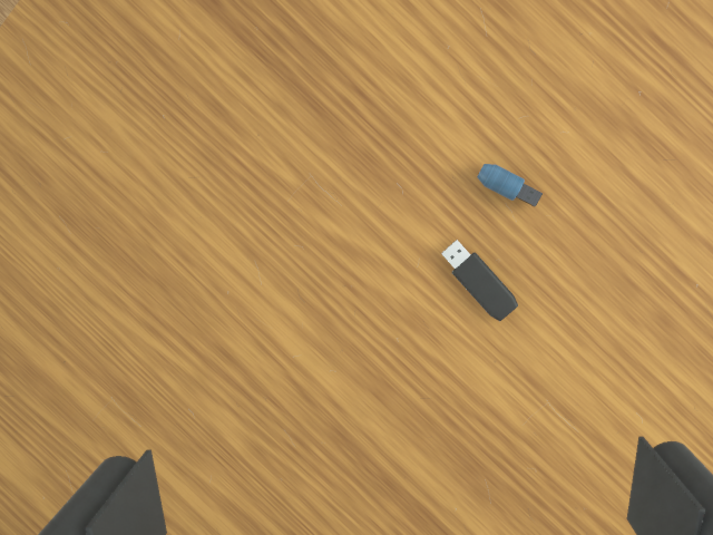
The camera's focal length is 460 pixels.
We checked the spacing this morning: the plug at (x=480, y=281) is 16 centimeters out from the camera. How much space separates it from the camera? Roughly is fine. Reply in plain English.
The plug at (x=480, y=281) has a depth from the camera of 16 centimeters.
